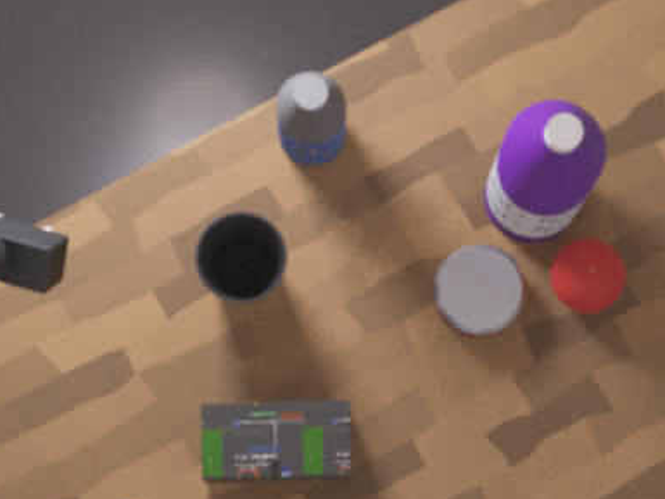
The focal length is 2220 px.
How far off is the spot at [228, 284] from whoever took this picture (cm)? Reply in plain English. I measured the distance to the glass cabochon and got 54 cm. Somewhere near 210 cm.
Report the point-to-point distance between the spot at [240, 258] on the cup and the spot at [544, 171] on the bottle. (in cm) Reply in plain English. Roughly 37 cm in a straight line.
